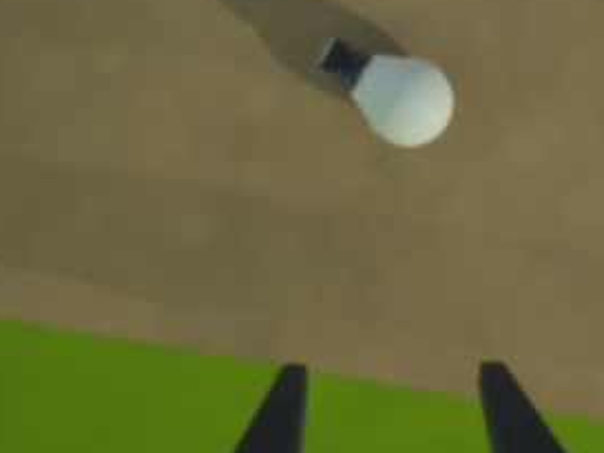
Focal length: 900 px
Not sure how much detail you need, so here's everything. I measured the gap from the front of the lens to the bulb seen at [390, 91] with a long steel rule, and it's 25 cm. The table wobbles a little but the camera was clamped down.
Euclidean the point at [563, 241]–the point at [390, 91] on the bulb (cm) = 8.2
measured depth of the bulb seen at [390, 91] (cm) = 25
